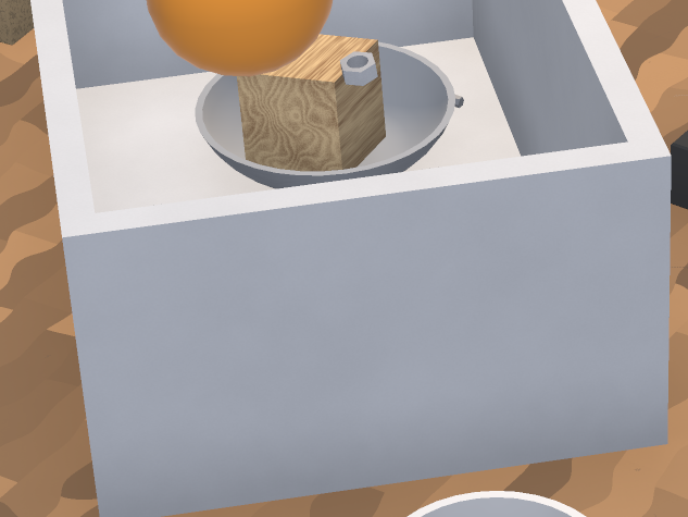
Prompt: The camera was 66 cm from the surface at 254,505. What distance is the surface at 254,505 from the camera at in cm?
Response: 66cm

